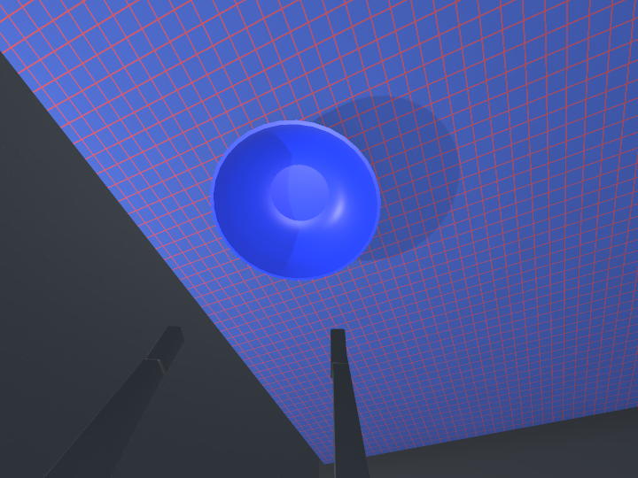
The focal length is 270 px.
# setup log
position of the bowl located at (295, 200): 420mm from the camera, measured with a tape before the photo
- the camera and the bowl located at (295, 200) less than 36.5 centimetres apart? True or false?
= False
